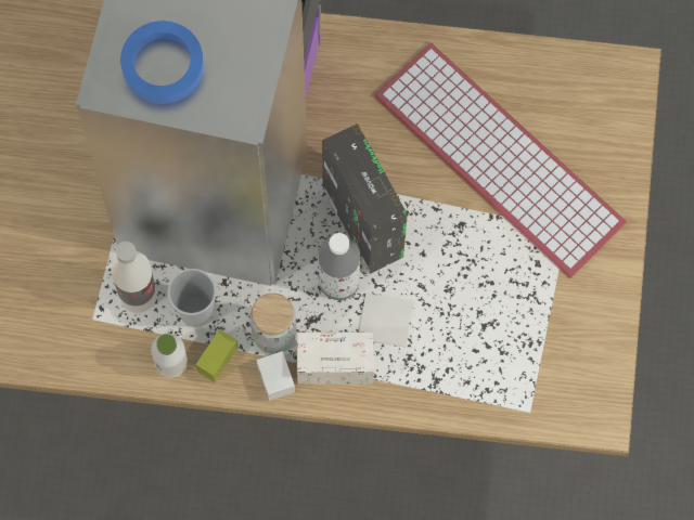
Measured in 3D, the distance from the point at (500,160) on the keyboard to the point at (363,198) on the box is 33 cm.
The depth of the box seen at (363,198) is 363 cm.
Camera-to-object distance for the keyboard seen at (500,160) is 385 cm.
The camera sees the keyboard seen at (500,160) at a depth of 385 cm.
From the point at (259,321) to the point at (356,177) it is 26 cm.
